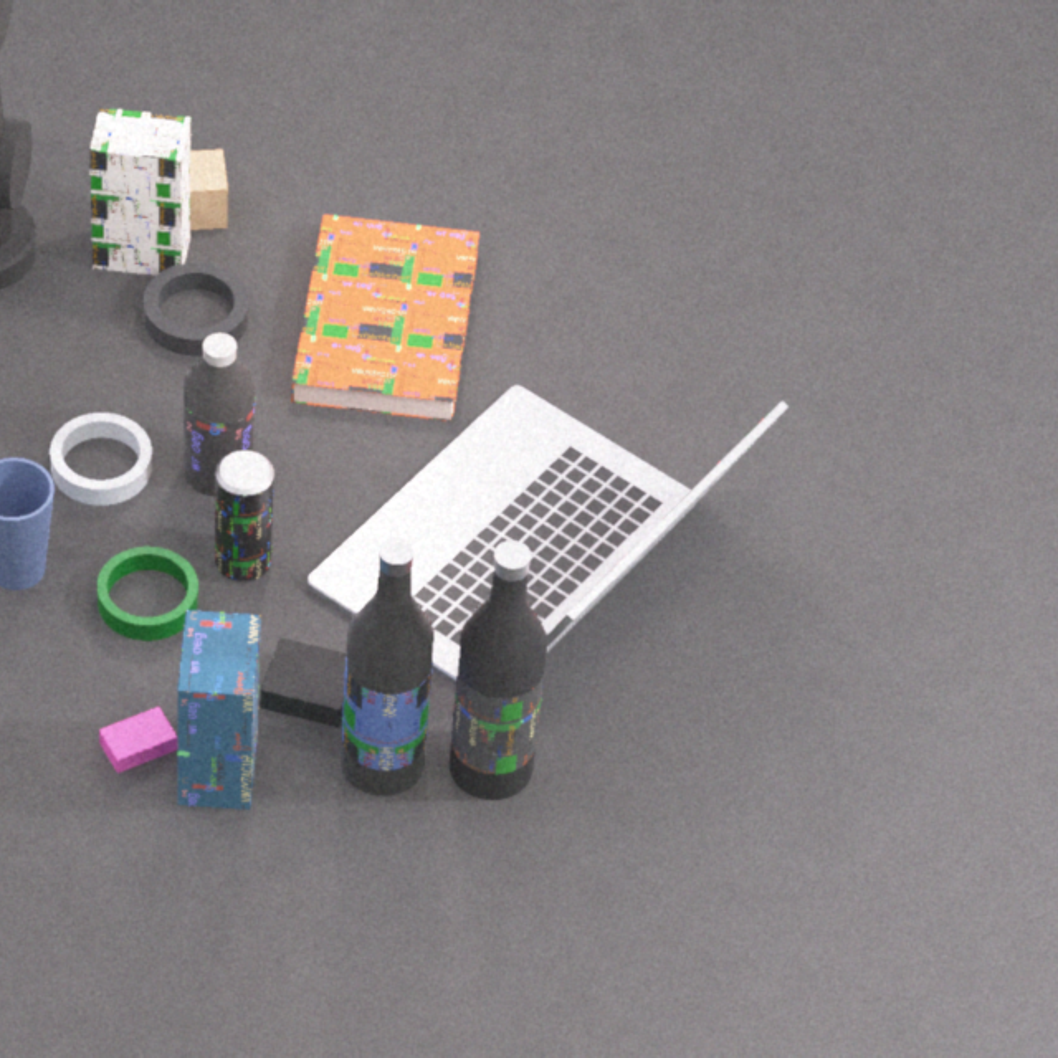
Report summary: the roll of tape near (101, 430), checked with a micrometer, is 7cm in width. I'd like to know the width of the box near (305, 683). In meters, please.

0.05 meters

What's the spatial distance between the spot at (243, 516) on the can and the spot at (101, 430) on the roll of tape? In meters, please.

0.18 meters

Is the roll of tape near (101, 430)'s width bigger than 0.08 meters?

no

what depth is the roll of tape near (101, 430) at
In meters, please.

2.83 meters

